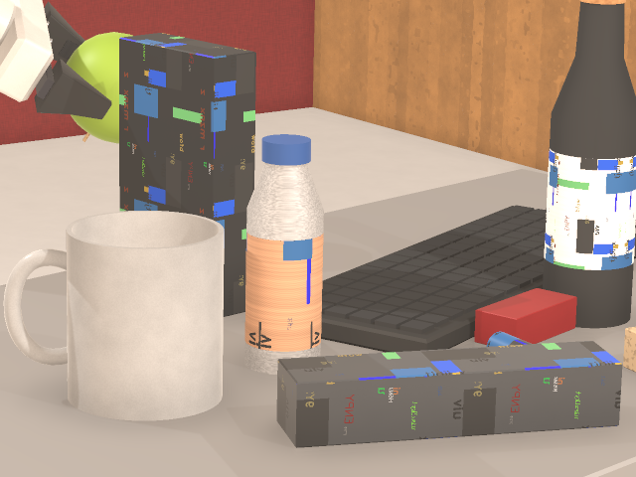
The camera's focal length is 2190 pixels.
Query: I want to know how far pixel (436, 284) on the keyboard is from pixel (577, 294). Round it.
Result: Roughly 0.1 metres.
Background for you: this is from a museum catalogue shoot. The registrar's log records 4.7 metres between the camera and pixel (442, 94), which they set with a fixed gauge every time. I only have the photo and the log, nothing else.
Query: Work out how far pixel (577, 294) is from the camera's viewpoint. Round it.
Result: 1.3 metres.
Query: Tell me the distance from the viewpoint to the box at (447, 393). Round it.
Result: That's 1.1 metres.
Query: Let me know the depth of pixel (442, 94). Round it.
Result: I'll go with the given 4.7 metres.
